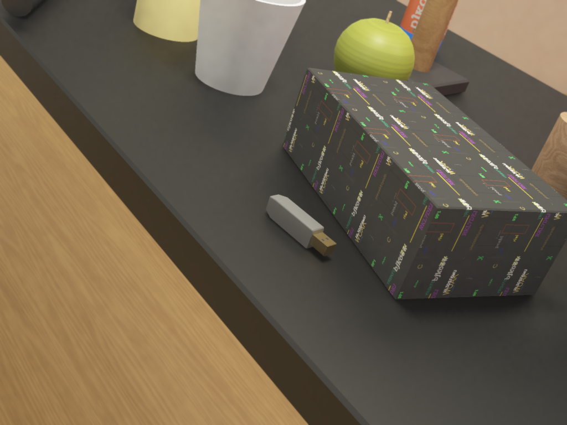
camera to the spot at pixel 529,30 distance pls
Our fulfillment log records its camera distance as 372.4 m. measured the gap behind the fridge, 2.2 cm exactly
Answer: That 372.4 m doesn't fit this picture. I'd estimate 372.4 cm.
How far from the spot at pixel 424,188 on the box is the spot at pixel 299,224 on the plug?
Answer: 7.6 cm
